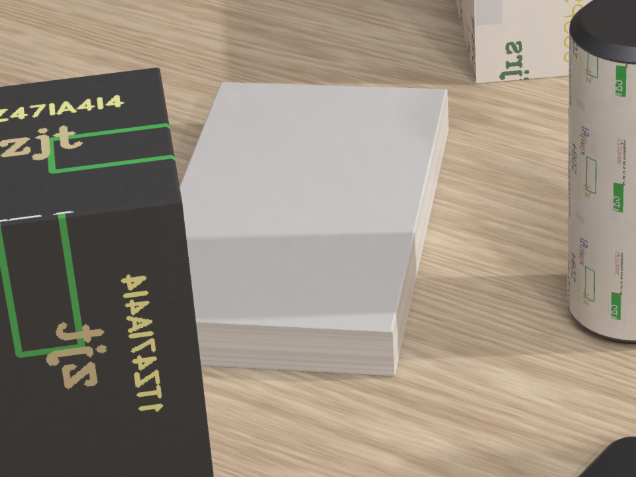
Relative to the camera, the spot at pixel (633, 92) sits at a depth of 78 centimeters.
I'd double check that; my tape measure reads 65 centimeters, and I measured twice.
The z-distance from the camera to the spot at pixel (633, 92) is 65 centimeters.
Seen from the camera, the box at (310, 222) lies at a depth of 74.4 centimeters.
